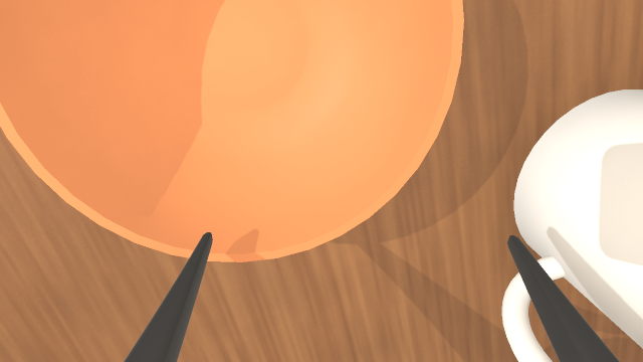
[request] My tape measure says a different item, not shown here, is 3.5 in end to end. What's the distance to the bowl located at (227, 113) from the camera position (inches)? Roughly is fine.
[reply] Approximately 6 in.
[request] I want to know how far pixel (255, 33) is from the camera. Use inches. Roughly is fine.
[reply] Looks like 6 in.
